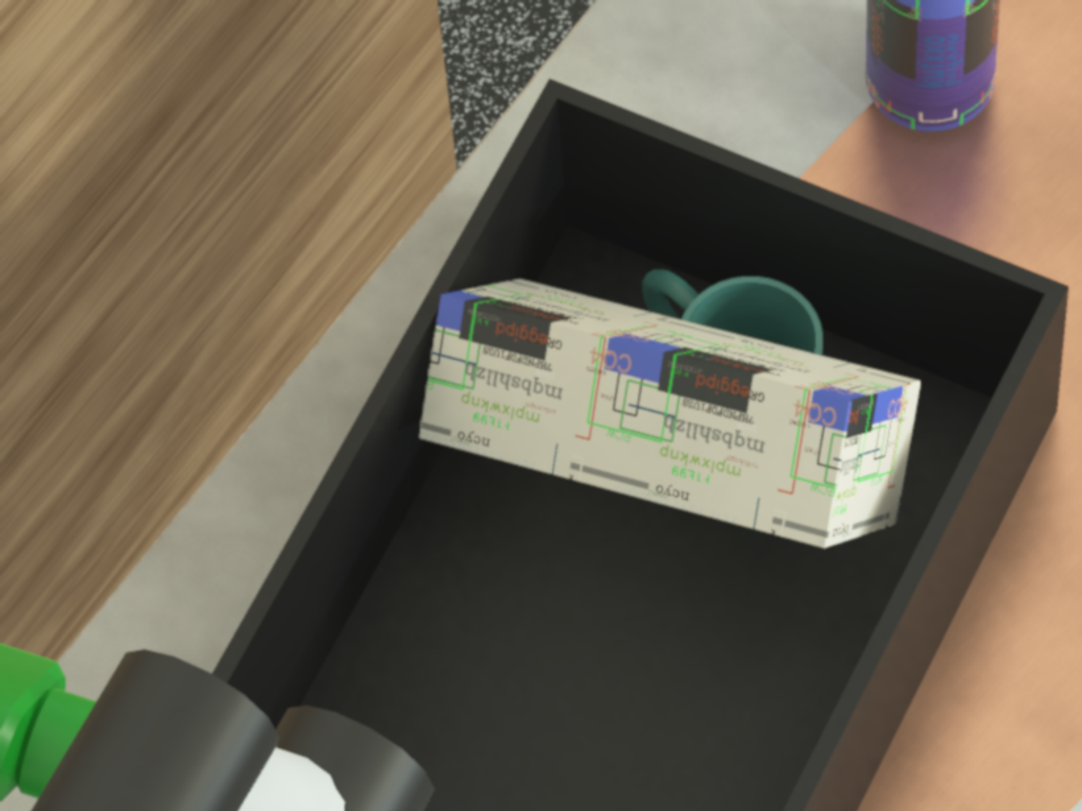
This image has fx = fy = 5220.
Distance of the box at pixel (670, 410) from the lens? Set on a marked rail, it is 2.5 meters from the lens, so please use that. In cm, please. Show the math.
Depth = 250.0 cm (as stated)
So the depth is 250.0 cm.
